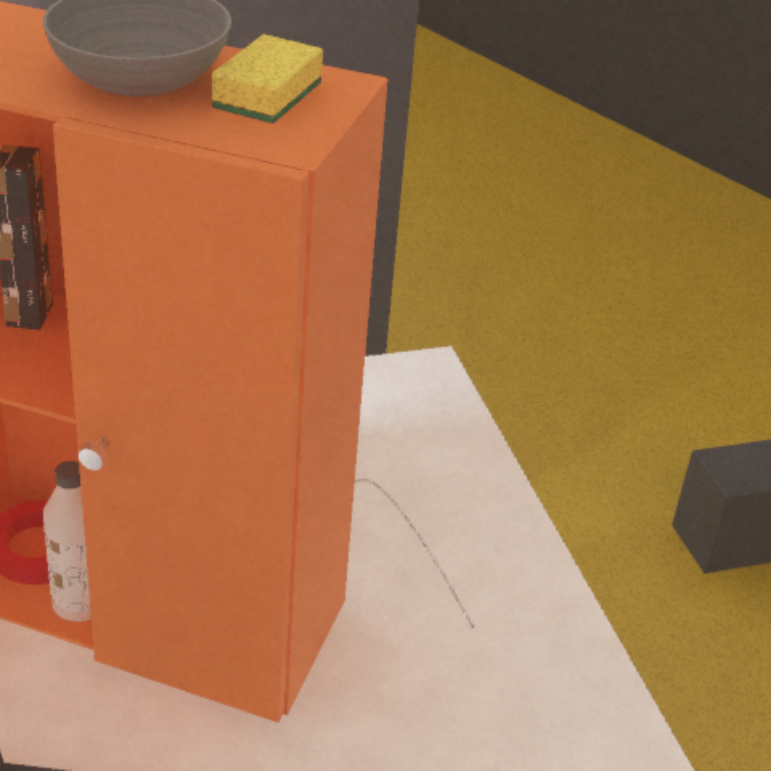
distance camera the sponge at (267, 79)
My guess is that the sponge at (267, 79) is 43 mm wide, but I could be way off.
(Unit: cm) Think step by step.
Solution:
Physical span ≈ 8.0 cm
Opposite edges: (220, 67), (312, 89)
Span in the image = √((312 - 220)² + (89 - 67)²) = 95 px
Focal length ≈ 1390 px
Depth = focal length · physical span / span in the image = 1390 · 8.0 / 95 = 117.1 cm
